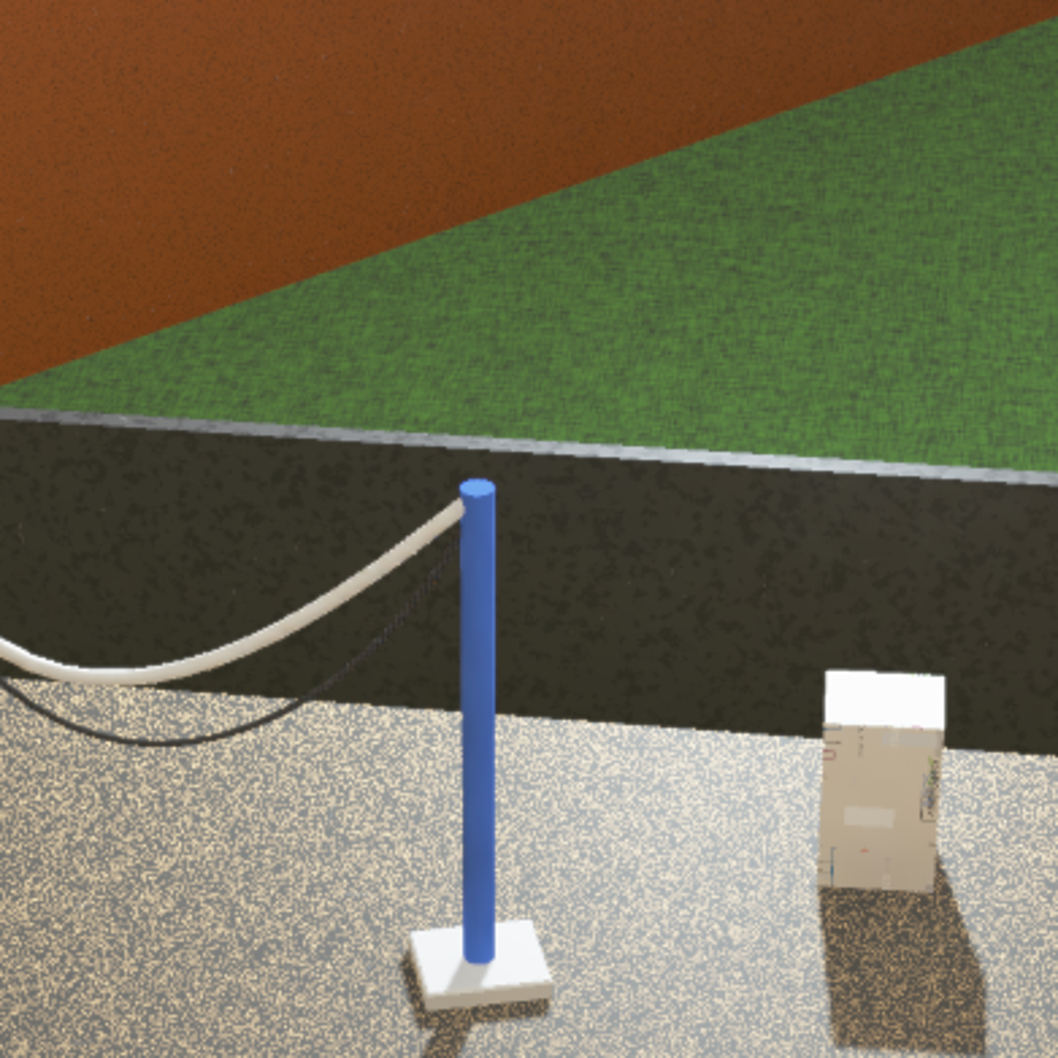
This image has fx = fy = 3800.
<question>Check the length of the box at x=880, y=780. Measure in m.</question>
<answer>0.14 m.</answer>
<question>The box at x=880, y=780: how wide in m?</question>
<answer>0.08 m.</answer>
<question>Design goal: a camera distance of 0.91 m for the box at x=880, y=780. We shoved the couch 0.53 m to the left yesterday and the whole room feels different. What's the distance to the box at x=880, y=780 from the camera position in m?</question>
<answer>2.5 m.</answer>
